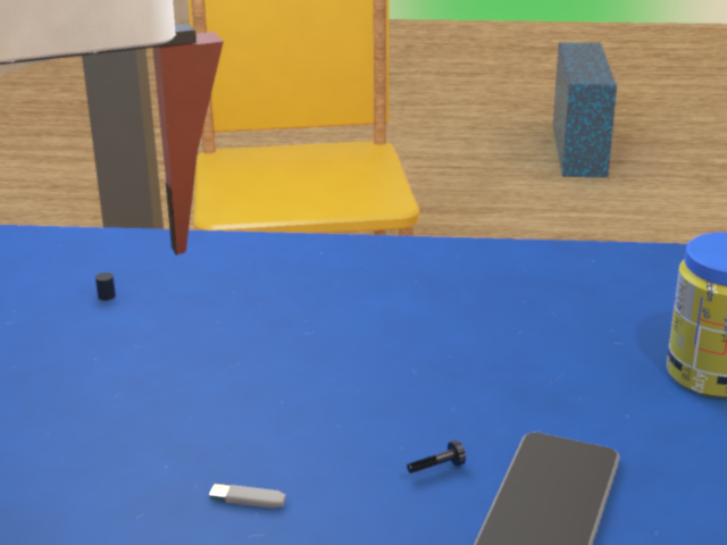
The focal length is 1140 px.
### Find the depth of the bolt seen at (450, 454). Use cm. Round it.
84

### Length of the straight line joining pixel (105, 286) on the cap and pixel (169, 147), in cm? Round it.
58

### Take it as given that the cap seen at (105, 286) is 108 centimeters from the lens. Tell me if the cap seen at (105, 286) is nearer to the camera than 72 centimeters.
No.

